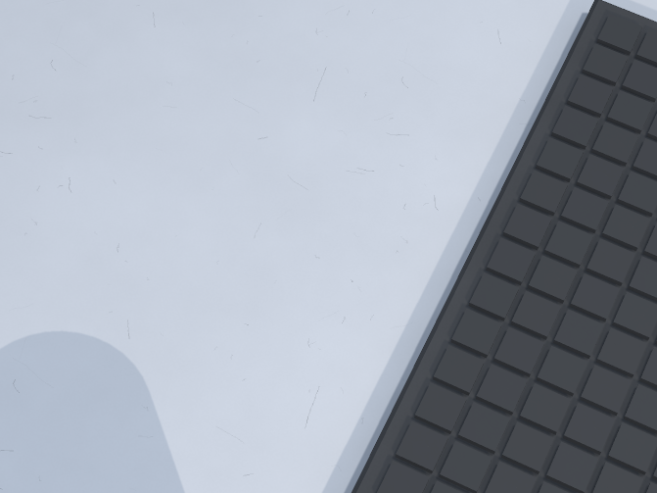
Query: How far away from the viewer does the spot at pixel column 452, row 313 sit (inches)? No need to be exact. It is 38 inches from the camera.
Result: 38 inches.
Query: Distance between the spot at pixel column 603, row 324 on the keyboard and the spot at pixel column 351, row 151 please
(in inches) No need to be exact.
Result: 7 inches.
